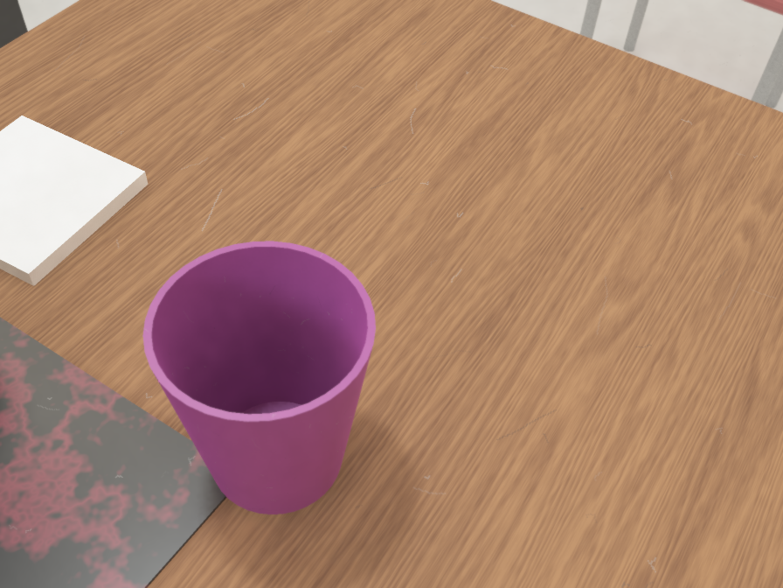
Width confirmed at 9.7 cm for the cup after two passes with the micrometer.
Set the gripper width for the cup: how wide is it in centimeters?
9.7 cm.
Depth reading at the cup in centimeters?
47.5 cm.
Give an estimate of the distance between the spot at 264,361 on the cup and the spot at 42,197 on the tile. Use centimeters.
22.3 cm.
